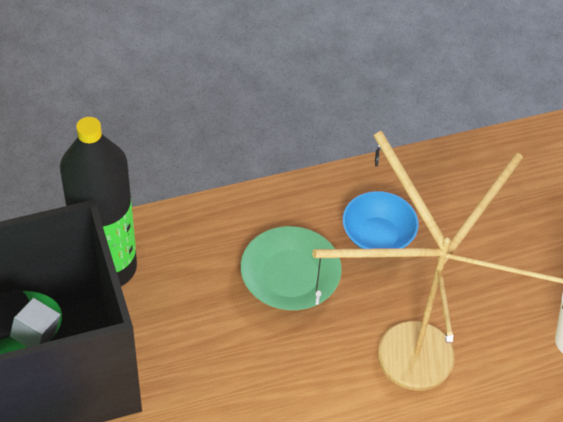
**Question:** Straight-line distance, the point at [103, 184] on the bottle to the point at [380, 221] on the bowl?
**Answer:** about 0.47 m

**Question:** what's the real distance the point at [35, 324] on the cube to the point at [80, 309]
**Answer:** about 0.24 m

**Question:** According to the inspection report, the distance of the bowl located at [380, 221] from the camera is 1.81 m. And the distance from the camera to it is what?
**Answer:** 1.81 m

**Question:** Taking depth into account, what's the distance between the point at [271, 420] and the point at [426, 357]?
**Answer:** about 0.23 m

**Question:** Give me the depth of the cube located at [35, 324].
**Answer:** about 1.46 m

